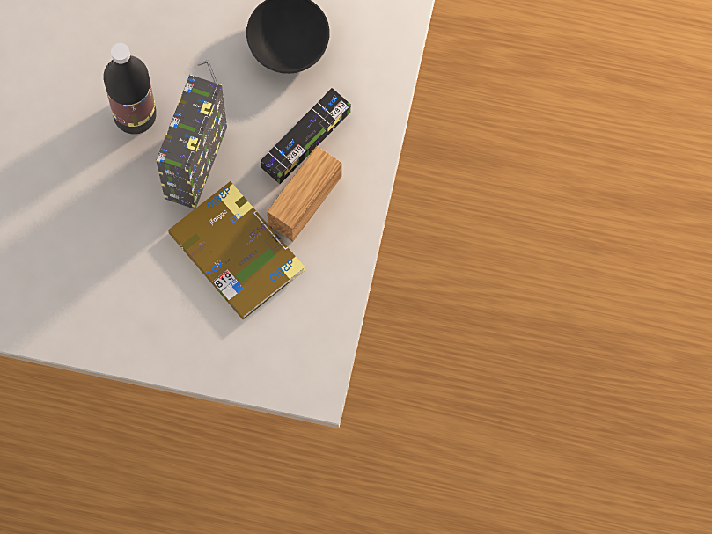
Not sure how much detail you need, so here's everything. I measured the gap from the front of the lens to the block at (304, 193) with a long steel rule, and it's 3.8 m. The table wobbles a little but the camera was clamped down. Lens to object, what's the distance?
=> 3.8 m.
